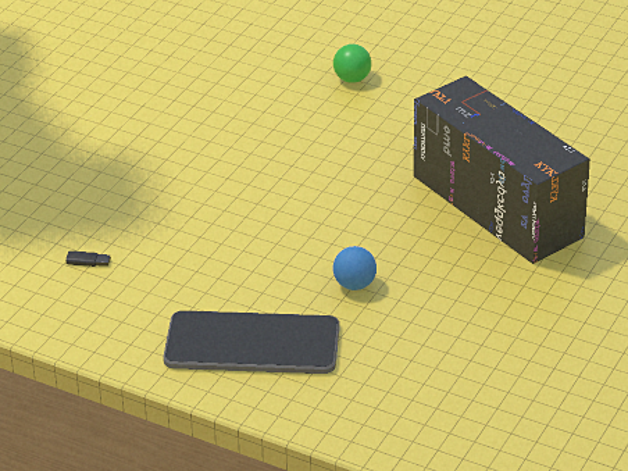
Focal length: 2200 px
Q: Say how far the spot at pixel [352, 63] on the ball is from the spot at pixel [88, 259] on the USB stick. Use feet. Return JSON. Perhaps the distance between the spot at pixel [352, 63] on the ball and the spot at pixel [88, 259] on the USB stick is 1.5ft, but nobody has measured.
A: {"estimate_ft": 1.2}
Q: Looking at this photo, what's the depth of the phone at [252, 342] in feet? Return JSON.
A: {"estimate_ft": 6.3}
